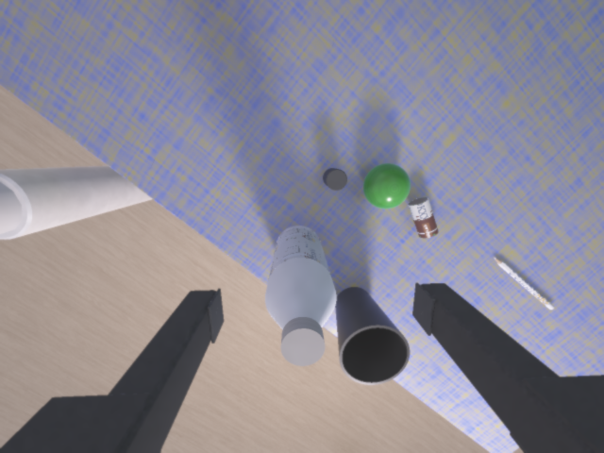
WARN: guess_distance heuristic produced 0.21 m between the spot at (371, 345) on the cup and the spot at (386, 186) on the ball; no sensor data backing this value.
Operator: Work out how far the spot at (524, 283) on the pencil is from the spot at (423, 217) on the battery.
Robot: roughly 0.208 m
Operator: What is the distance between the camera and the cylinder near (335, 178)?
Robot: roughly 0.308 m
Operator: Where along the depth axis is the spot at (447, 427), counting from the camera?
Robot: roughly 1.473 m
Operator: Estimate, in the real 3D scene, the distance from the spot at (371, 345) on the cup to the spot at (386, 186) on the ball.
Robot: roughly 0.214 m
